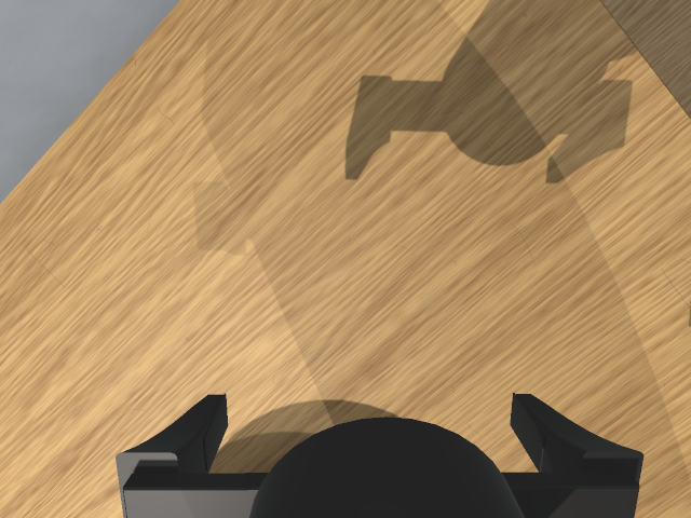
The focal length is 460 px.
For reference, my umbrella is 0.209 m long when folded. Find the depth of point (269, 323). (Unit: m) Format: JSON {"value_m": 0.291}
